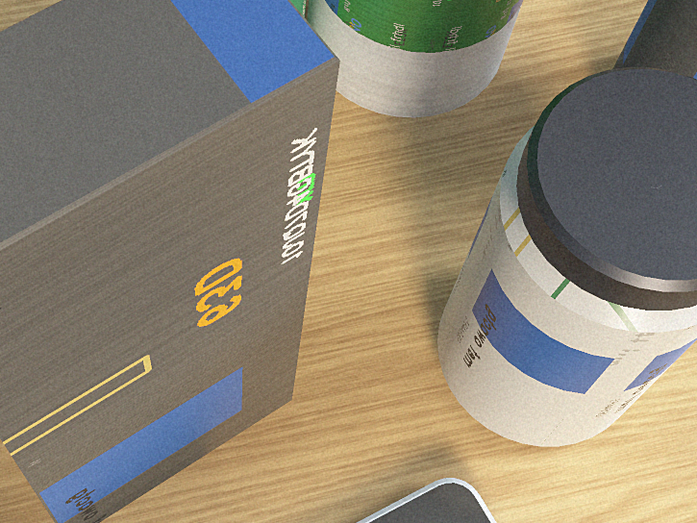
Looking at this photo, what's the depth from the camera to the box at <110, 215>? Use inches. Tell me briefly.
I'd estimate 7.8 inches.
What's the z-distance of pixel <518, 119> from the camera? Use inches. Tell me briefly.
17 inches, roughly.
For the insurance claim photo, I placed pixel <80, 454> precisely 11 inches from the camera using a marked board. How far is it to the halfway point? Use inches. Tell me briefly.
Going by the figure you gave, it's 5.5 inches.
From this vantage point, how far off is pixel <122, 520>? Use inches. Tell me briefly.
It's 13.5 inches away.
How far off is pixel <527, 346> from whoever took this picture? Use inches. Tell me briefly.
The depth is 11.9 inches.
